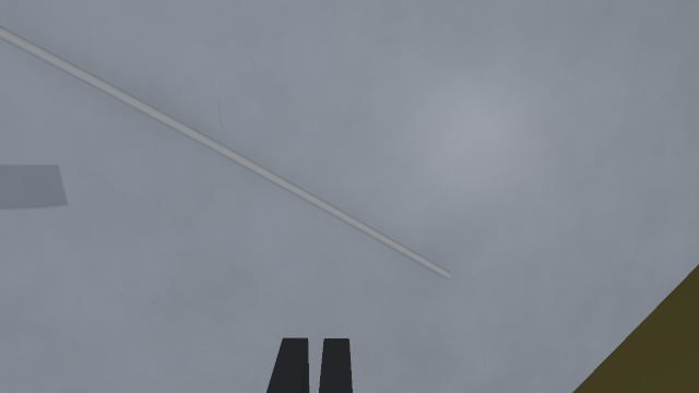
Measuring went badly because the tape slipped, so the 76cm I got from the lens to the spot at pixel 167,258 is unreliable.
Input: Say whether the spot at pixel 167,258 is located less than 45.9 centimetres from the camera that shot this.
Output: Yes.
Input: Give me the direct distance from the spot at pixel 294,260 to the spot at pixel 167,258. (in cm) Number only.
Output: 7.7
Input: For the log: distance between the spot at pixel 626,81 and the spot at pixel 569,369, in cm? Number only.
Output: 23.1
